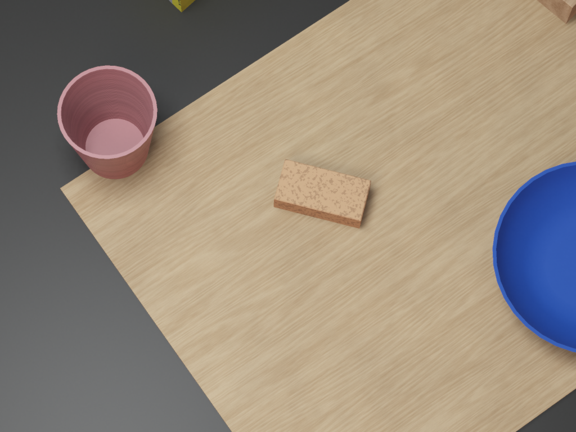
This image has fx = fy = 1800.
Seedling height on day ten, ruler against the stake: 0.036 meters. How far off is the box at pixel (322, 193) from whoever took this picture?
1.49 meters

